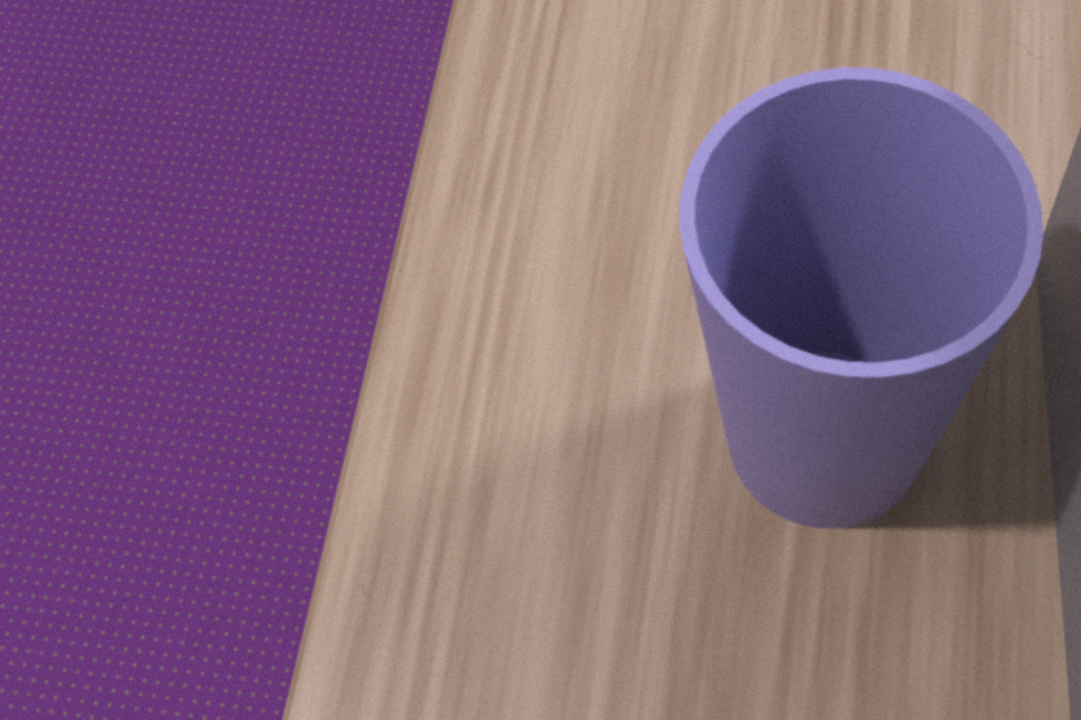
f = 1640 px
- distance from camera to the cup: 39.7cm
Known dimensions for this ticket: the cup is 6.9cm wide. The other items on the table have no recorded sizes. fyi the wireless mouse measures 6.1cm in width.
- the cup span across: 6.9cm
